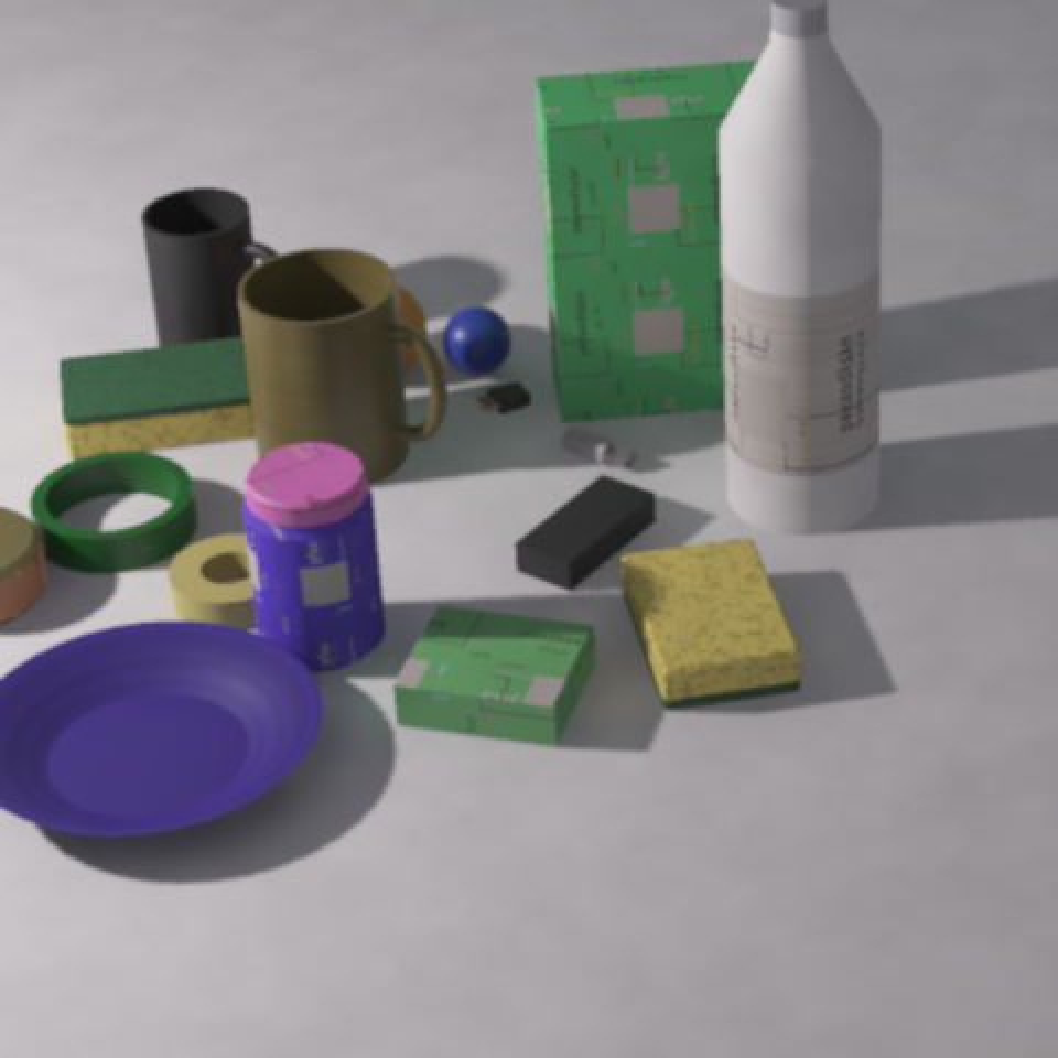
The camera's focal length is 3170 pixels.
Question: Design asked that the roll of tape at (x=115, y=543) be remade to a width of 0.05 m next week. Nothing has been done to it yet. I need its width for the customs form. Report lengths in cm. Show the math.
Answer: Distance from the camera ≈ 179.9 cm
Edges: (36, 523), (196, 500)
Size in pixels = √((196 − 36)² + (523 − 500)²) = 162 px
Real size = distance from the camera × size in pixels / focal length = 179.9 × 162 / 3170 = 9.2 cm
